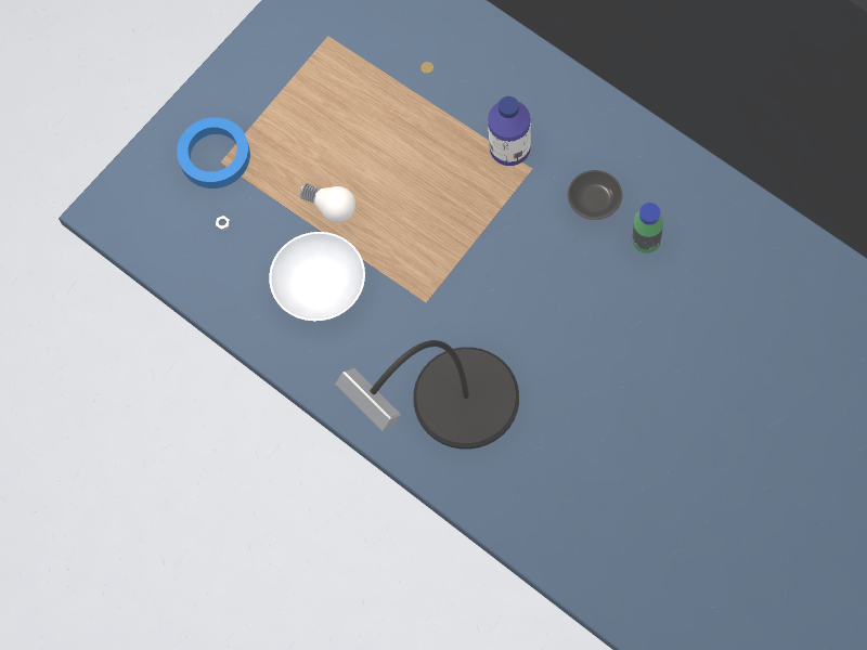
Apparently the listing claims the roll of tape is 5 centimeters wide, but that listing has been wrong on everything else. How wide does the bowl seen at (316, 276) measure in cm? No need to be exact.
roughly 14 centimeters
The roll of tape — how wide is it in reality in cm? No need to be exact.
roughly 11 centimeters
